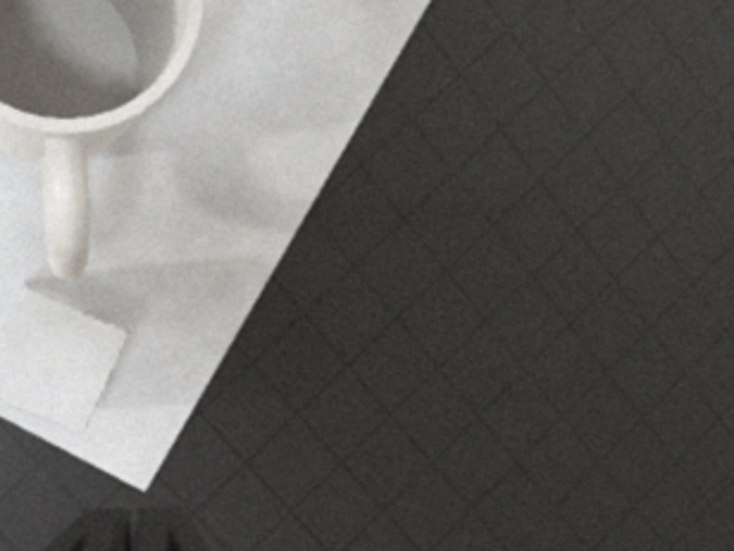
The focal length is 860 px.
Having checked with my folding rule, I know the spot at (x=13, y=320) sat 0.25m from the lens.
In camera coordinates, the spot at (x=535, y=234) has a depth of 0.36m.
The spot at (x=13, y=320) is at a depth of 0.25m.
